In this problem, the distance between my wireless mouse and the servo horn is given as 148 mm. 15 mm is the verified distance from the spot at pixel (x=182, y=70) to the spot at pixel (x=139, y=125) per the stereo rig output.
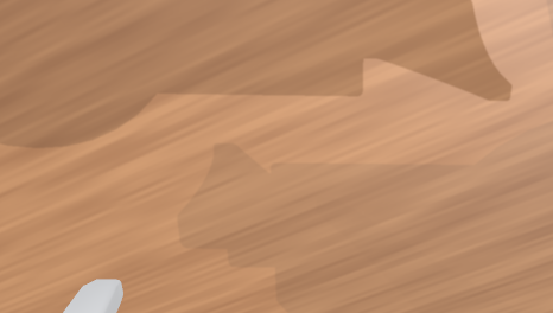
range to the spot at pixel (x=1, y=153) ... 133 mm
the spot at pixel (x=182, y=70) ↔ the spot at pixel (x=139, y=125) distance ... 15 mm
